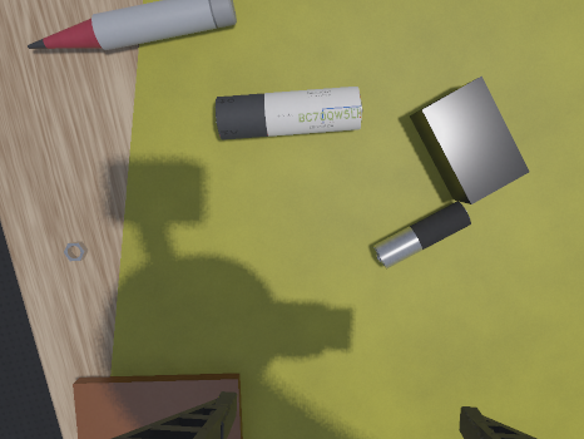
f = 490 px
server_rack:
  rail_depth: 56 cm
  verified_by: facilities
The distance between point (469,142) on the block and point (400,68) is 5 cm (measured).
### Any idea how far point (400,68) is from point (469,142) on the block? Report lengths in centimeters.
I'll go with the given 5 centimeters.

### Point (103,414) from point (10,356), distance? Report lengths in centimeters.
95.5 centimeters

